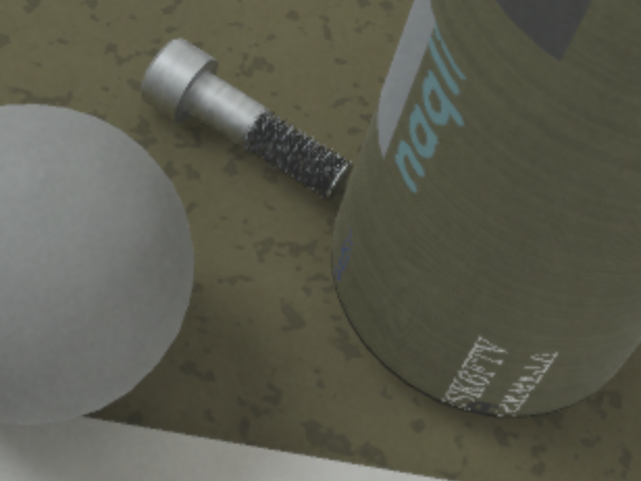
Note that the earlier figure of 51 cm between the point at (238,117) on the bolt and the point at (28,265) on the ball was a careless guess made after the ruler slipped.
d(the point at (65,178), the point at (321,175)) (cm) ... 6
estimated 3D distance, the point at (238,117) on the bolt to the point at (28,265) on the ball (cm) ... 7
